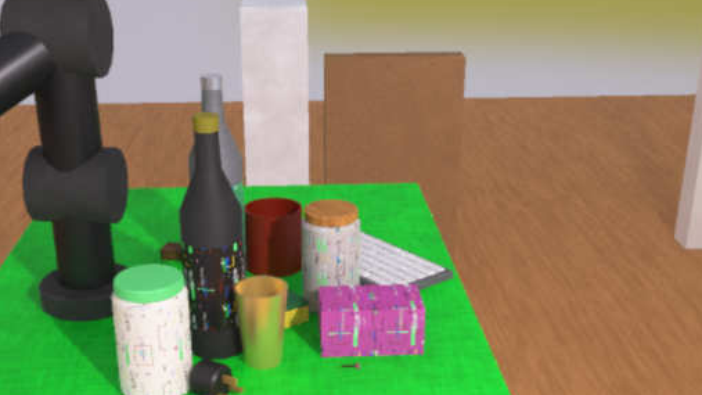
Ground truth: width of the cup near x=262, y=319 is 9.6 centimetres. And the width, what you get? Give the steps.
True span: about 9.6 cm (given)
No estimate is needed, so the answer is 9.6 cm.
